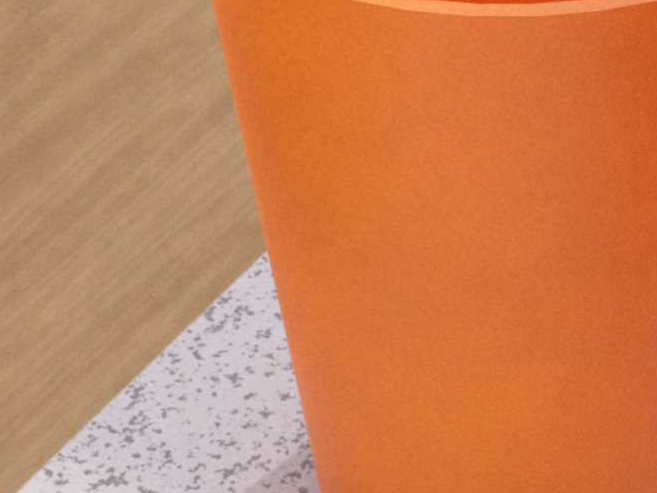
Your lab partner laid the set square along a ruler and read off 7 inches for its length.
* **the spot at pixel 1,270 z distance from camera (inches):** 30
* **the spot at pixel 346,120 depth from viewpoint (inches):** 12
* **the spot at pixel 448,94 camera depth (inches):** 12
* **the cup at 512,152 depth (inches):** 12
